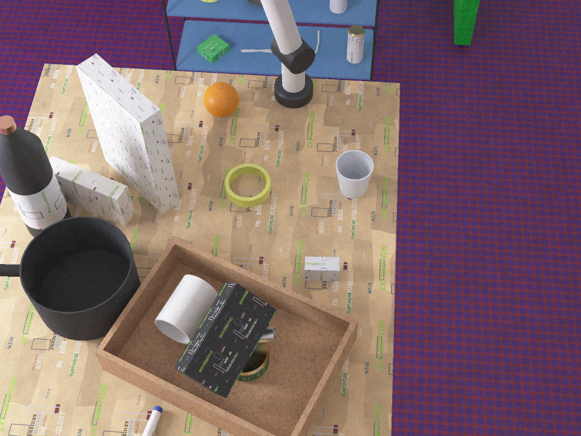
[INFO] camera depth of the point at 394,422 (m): 2.3
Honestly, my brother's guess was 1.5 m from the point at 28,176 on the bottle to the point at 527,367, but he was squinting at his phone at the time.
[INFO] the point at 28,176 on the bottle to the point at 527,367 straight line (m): 1.4
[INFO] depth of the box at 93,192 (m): 1.7
